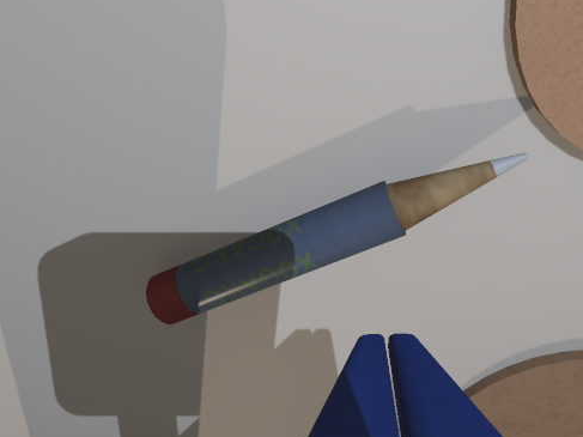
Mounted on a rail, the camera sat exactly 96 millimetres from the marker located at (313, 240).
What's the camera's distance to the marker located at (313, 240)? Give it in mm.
96
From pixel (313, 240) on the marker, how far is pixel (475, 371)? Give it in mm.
66
